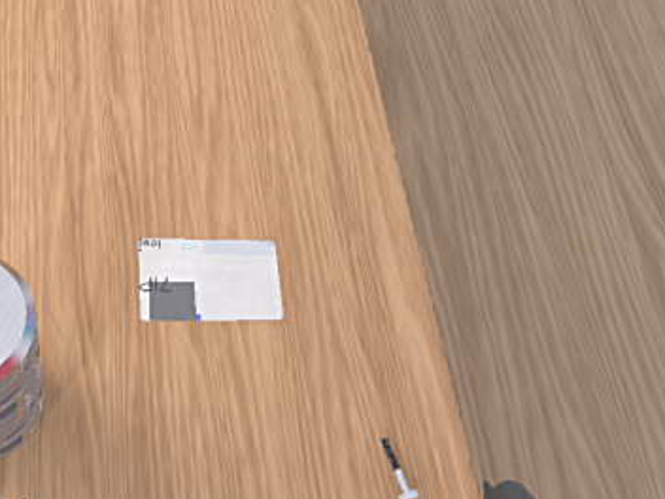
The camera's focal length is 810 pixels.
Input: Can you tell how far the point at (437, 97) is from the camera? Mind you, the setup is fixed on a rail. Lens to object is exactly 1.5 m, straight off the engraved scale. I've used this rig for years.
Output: 1.5 m.
